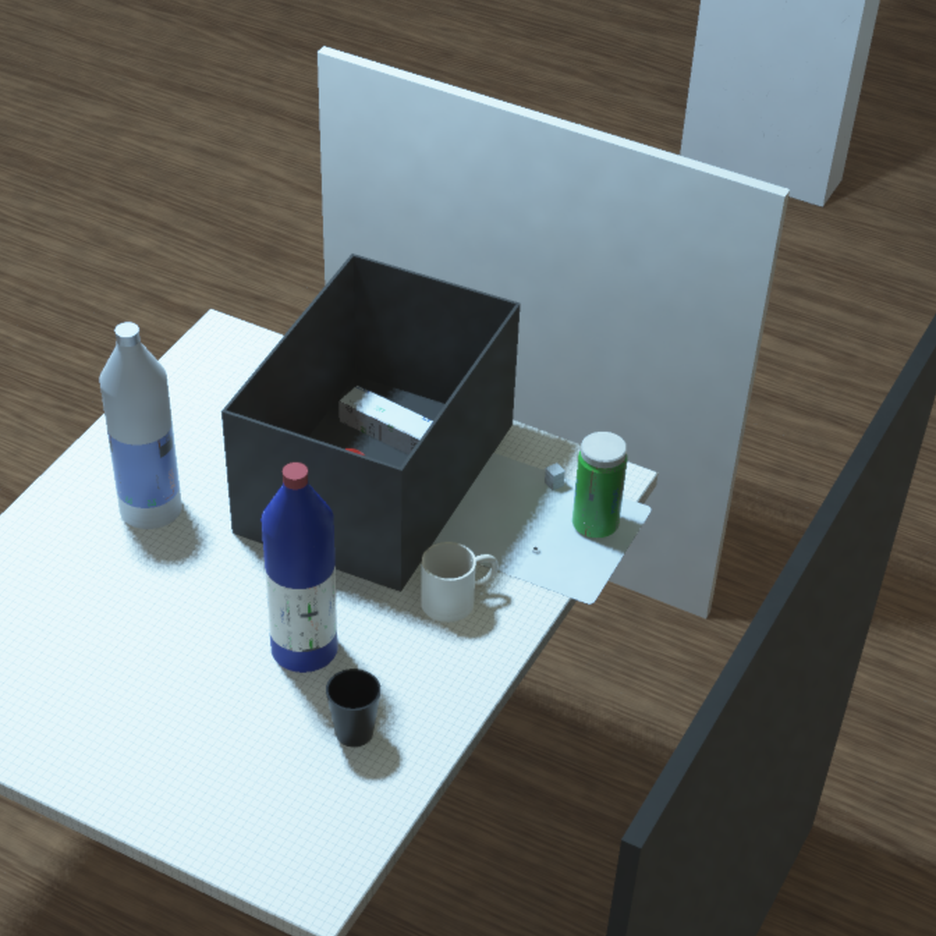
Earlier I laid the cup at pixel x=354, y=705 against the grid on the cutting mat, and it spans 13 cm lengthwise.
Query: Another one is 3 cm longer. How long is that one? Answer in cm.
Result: 16
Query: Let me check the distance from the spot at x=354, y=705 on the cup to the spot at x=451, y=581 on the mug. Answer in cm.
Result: 29
